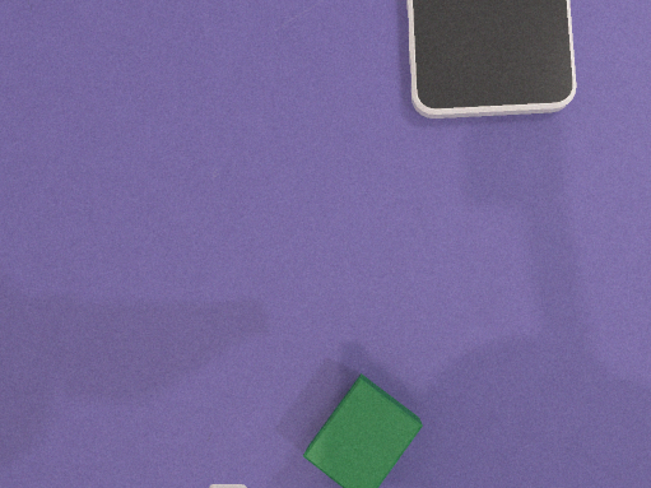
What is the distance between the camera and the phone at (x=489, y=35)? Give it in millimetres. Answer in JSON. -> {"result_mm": 250}
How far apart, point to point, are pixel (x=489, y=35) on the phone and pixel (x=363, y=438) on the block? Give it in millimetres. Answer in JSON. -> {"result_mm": 177}
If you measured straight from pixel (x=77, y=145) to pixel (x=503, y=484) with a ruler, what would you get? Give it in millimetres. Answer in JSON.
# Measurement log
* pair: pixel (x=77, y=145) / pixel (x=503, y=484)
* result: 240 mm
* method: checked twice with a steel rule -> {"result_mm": 240}
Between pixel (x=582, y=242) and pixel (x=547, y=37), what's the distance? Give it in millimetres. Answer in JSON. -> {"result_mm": 90}
